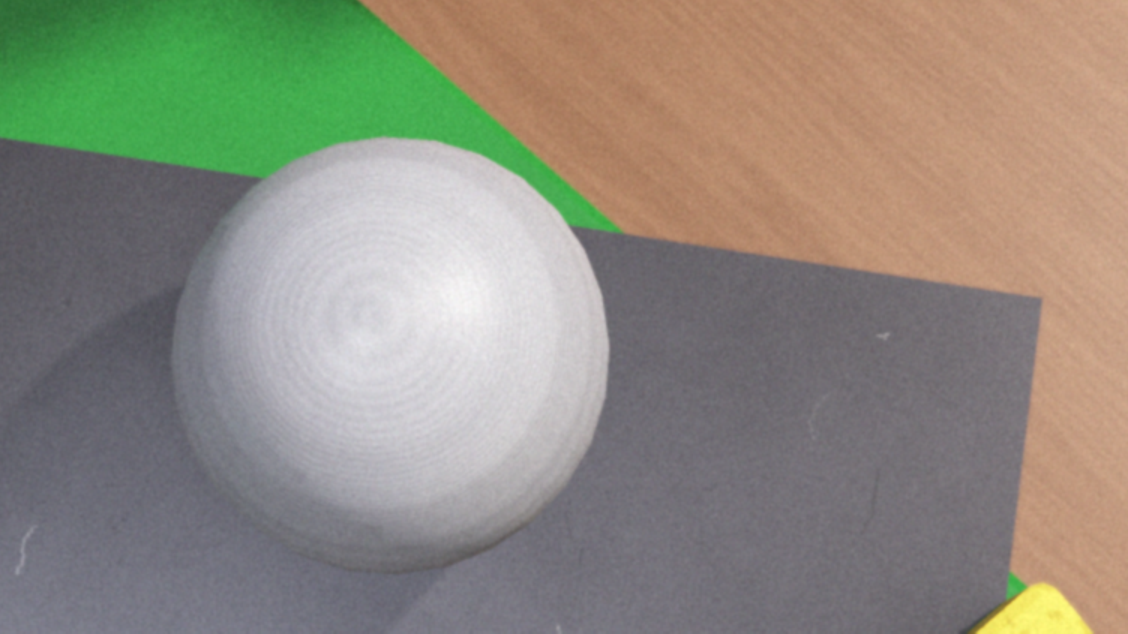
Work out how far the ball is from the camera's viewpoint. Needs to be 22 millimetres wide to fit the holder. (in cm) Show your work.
True size: about 6.4 cm
Edges: (206, 244), (577, 466)
Size in pixels = sqrt((577 - 206)^2 + (466 - 244)^2) = 432 px
Focal length: about 2730 px
Depth = focal length * true size / size in pixels = 2730 * 6.4 / 432 = 40.4 cm
